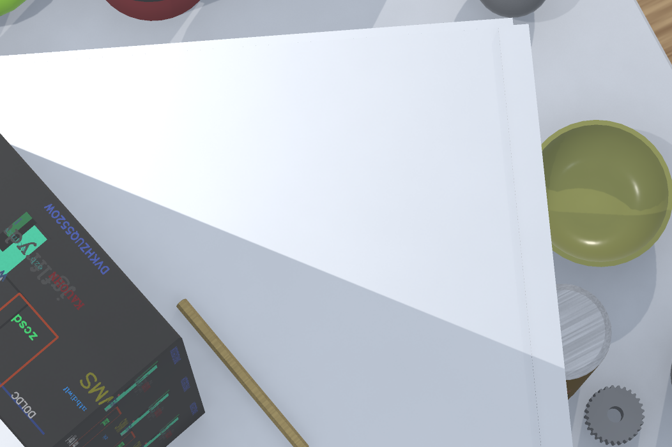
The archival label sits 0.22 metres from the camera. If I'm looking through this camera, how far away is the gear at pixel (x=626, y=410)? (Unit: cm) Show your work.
Physical size: about 3.4 cm
Edges: (593, 394), (634, 435)
Size in the image = sqrt((634 - 593)^2 + (435 - 394)^2) = 58 px
Focal length: about 2390 px
Depth = focal length * physical size / size in the image = 2390 * 3.4 / 58 = 140.1 cm
